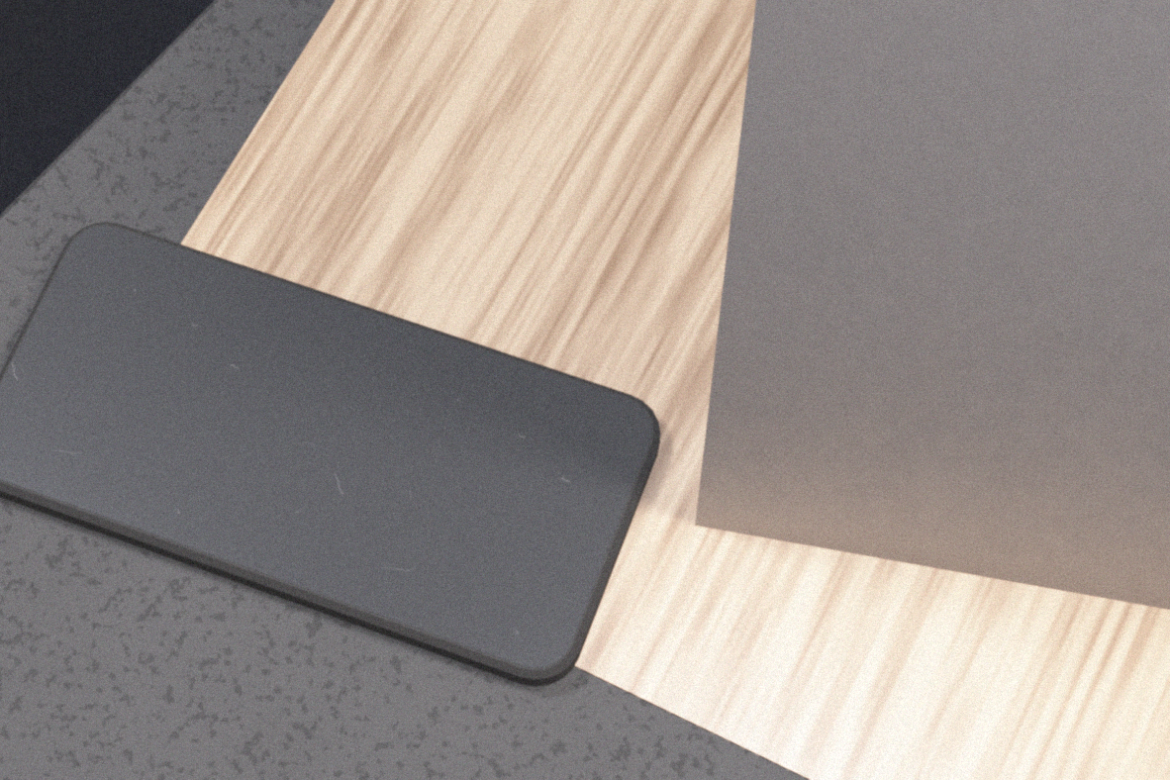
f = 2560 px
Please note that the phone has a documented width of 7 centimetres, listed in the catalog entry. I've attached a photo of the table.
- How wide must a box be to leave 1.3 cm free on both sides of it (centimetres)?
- 9.6 cm.
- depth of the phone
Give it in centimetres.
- 56.2 cm.
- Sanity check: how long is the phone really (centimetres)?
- 14.4 cm.
